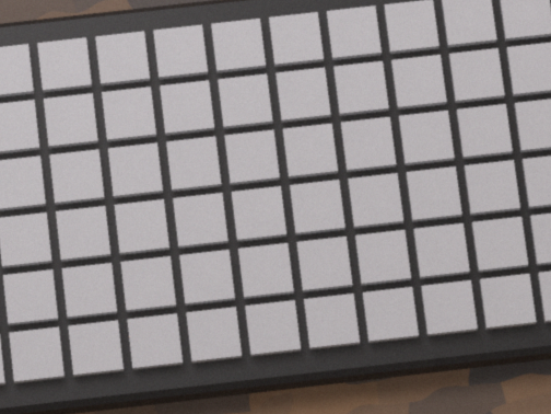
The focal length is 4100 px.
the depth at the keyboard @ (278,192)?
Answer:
About 1.32 m
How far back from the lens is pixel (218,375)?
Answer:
About 1.31 m
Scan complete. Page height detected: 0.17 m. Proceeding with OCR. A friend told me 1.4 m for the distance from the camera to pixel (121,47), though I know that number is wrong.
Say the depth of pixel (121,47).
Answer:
About 1.34 m
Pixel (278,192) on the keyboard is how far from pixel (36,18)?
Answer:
About 0.1 m
